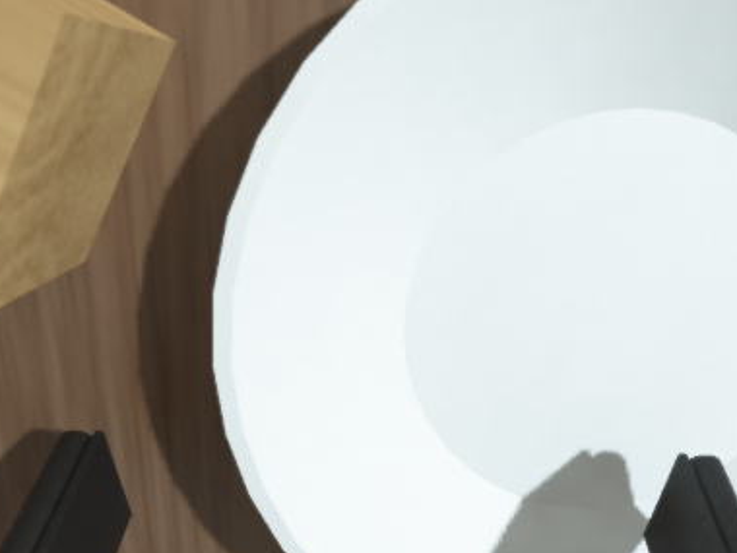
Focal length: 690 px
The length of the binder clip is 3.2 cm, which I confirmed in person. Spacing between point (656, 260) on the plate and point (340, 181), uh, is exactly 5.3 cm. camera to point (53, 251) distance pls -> Seen from the camera, point (53, 251) lies at a depth of 10.1 cm.
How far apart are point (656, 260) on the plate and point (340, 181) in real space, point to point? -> Measured point to point, point (656, 260) on the plate and point (340, 181) are 5.3 cm apart.
